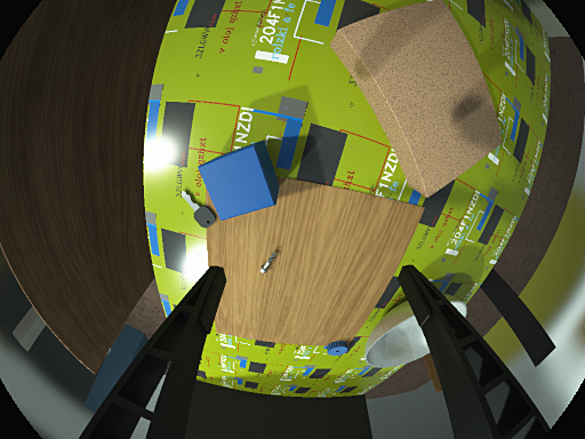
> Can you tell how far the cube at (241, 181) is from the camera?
approx. 15.4 cm
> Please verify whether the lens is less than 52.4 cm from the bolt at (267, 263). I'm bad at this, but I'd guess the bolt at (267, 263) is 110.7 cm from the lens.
yep
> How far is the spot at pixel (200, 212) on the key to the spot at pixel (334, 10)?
approx. 25.9 cm
